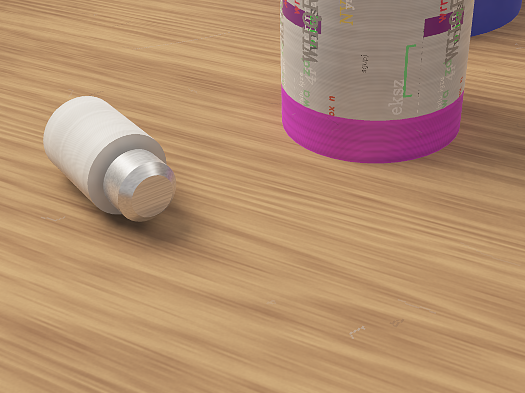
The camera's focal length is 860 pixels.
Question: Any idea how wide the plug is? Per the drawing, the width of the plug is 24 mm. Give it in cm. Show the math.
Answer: True size = 2.4 cm (your figure)
No estimate is needed, so the answer is 2.4 cm.
